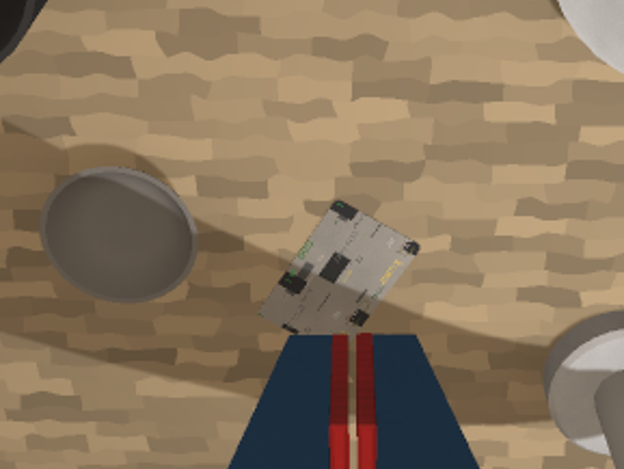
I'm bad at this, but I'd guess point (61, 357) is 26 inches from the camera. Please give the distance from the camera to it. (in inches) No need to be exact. 20 inches
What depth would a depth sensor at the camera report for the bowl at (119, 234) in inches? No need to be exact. 18 inches
